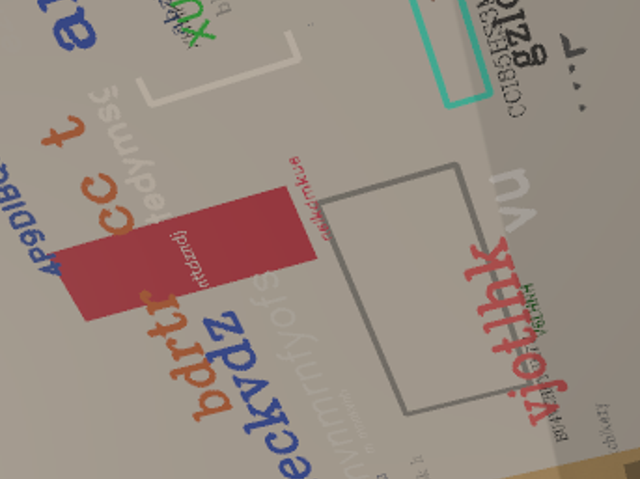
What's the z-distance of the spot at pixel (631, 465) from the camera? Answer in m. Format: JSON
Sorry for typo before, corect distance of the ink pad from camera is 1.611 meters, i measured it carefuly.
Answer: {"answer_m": 0.247}
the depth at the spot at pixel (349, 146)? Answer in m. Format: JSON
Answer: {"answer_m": 0.206}
